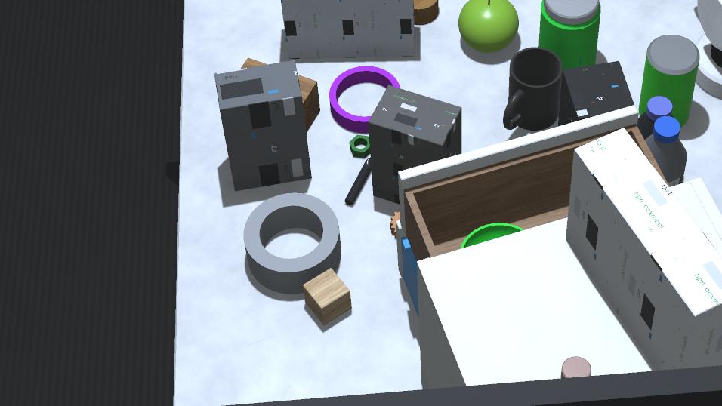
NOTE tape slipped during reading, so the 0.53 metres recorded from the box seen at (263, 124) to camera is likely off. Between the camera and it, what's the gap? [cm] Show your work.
Physical size ≈ 9.6 cm
Edge pixels: (224, 132), (304, 119)
Size in pixels = √((304 - 224)² + (132 - 119)²) = 81 px
Focal length ≈ 1590 px
Distance = focal length · physical size / size in pixels = 1590 · 9.6 / 81 = 188.4 cm
